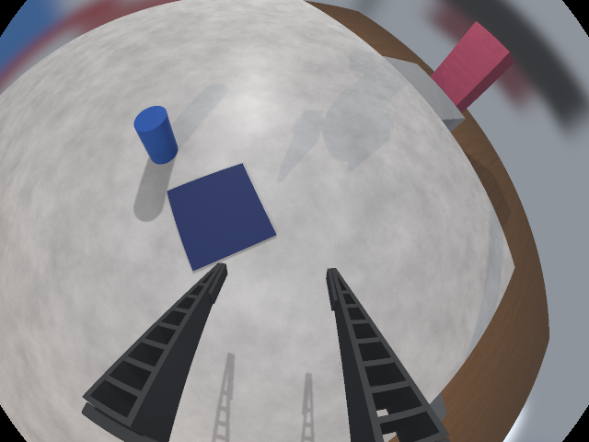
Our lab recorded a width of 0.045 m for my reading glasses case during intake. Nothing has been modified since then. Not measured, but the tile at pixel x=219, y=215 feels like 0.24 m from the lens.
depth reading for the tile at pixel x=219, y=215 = 0.195 m.
